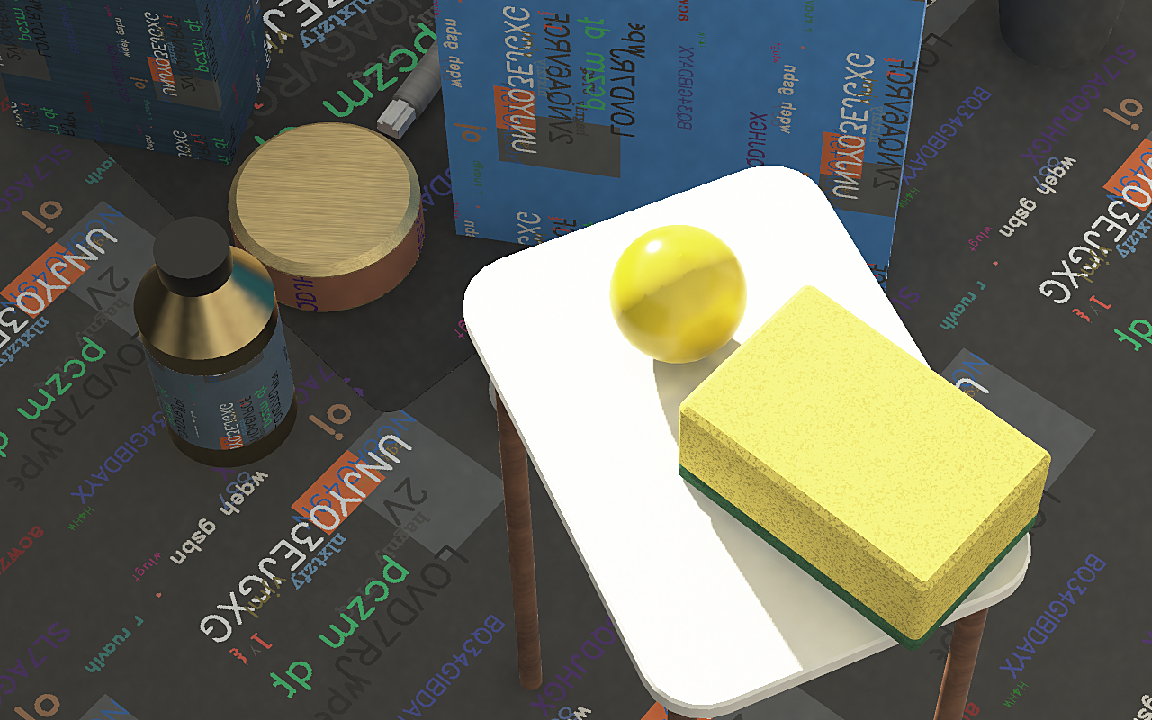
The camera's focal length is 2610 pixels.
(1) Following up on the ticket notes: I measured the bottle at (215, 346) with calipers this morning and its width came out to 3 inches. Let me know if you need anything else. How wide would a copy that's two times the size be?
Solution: 6 inches
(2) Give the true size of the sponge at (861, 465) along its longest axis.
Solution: 5.3 inches
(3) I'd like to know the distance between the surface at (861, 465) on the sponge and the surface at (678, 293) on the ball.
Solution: 4.3 inches
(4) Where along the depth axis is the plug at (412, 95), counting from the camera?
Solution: 64.7 inches
